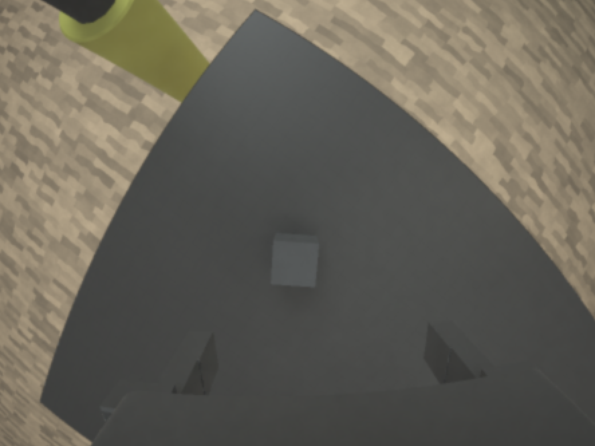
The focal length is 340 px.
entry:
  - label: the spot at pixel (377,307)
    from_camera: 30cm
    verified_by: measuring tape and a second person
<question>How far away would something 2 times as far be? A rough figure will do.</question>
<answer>60cm</answer>
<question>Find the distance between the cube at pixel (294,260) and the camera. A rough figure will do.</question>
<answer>26cm</answer>
